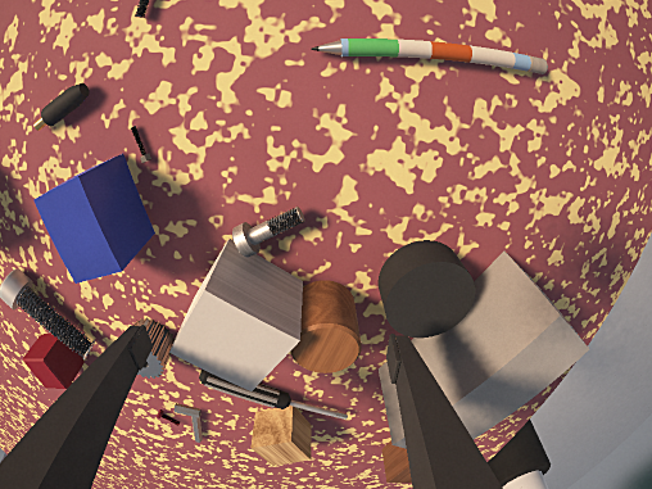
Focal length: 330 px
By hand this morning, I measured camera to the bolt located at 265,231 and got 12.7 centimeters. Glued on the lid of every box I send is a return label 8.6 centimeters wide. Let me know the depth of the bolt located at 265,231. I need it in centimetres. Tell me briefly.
That's given as 12.7 cm.
